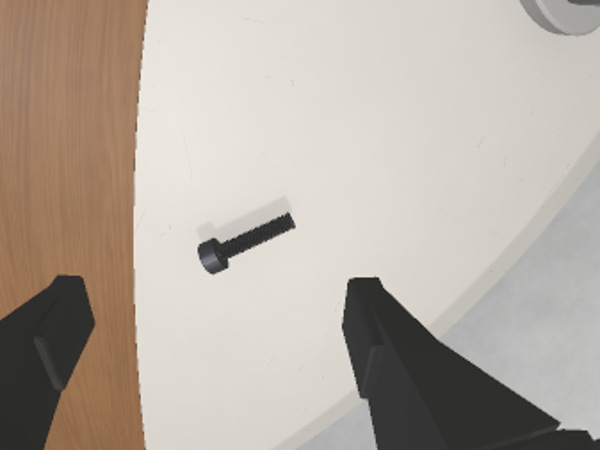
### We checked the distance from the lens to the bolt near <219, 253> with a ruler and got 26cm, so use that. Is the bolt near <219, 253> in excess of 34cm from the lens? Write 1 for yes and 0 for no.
0

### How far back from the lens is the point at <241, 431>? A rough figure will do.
37cm

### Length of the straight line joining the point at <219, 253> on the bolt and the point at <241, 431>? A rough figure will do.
22cm

